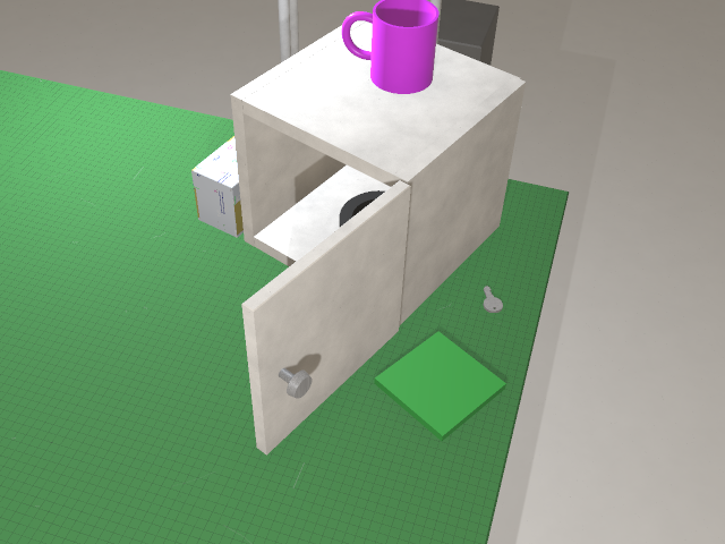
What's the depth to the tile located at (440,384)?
37.6 inches or so.
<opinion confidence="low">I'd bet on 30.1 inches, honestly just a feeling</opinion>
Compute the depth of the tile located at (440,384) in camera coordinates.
Depth: 37.6 inches.
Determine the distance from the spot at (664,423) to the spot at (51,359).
Around 50.2 inches.
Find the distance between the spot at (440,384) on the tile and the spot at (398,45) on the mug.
The distance is about 14.6 inches.
